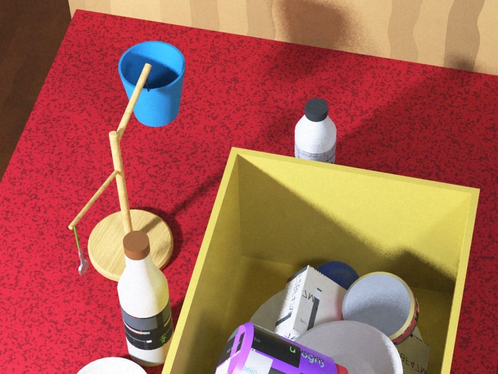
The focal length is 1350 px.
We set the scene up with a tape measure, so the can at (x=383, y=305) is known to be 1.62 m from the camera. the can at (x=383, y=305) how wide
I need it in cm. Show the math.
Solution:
Depth ≈ 162.0 cm, as given
Edge pixels: (349, 287), (417, 322)
Span in the image = √((417 - 349)² + (322 - 287)²) = 76 px
Real span = depth · span in the image / focal length = 162.0 · 76 / 1350 = 9.1 cm
